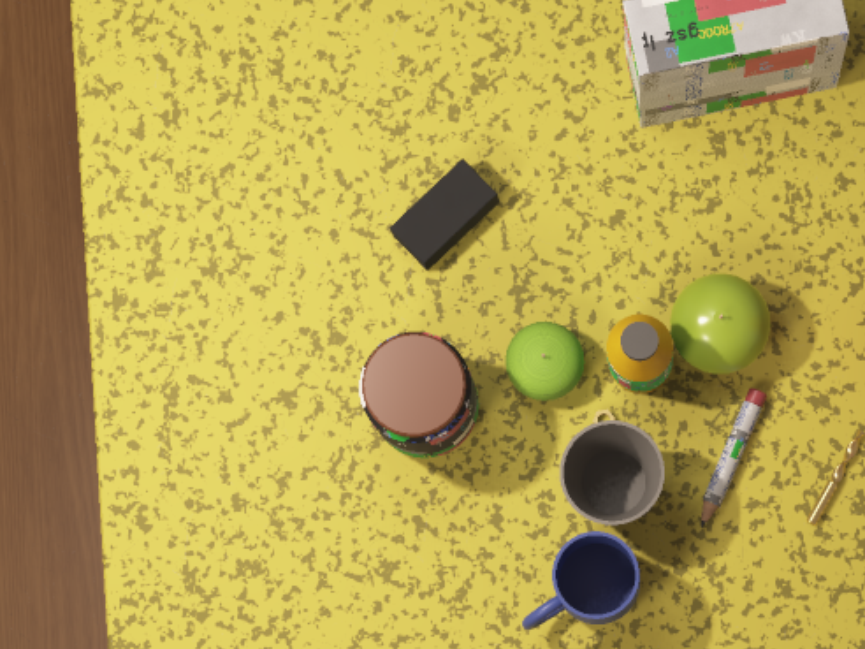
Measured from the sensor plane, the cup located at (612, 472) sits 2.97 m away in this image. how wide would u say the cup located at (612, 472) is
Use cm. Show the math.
Distance from the camera = 297.0 cm, as given
Opposite edges: (559, 473), (663, 473)
Apparent size = 663 − 559 = 104 px
Focal length ≈ 3680 px
Actual size = distance from the camera × apparent size ÷ focal length = 297.0 × 104 ÷ 3680 = 8.4 cm
